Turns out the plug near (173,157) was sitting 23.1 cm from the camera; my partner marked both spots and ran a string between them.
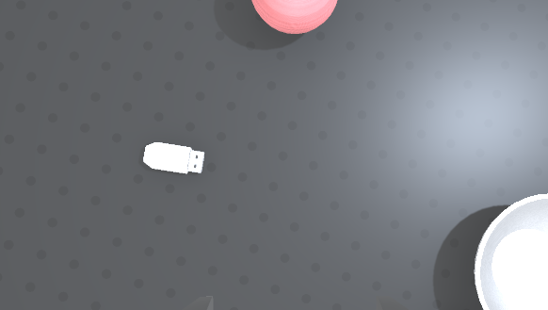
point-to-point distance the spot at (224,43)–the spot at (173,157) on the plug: 6.4 cm
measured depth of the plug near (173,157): 23.1 cm
